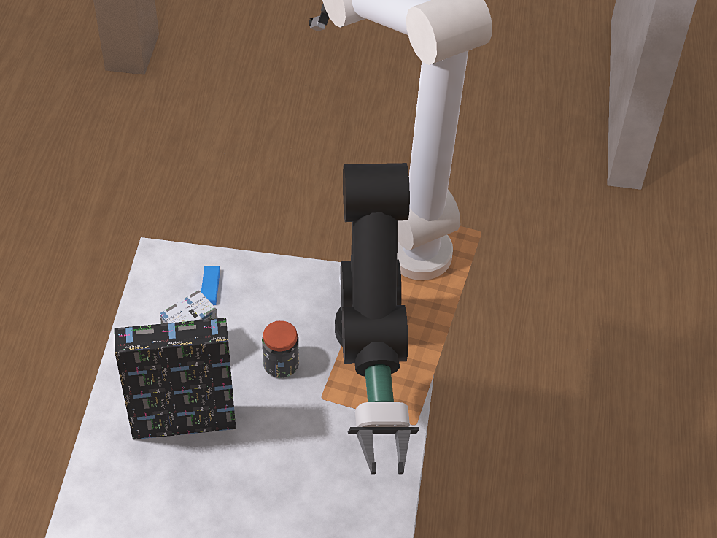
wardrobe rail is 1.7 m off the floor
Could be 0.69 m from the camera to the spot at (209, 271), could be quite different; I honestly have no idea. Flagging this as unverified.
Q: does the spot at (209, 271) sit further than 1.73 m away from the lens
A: yes
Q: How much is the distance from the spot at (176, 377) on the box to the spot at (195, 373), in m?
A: 0.04
